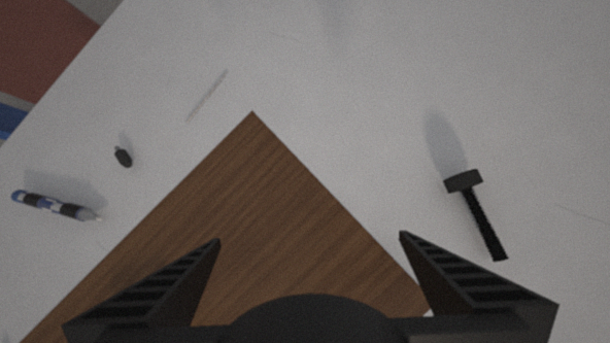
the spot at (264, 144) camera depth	26 cm
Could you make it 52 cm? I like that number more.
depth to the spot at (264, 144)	26 cm
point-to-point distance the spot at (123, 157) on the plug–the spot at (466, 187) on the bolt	33 cm
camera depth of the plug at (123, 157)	29 cm
